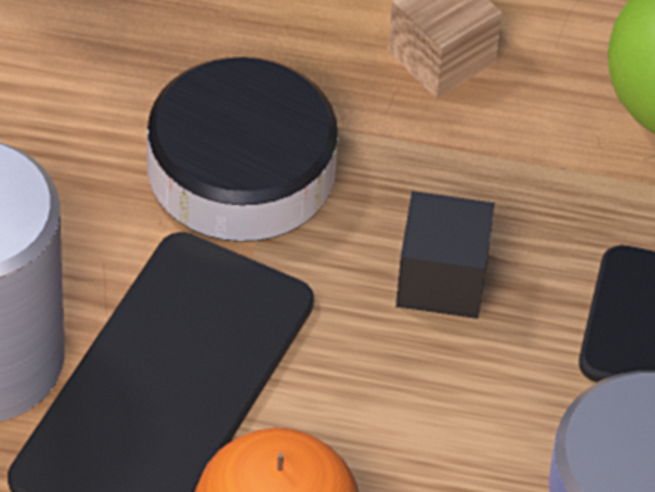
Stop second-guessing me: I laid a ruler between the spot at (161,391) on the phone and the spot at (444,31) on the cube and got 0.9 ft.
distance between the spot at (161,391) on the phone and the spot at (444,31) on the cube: 0.9 ft
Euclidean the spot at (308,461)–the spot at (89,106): 1.1 ft
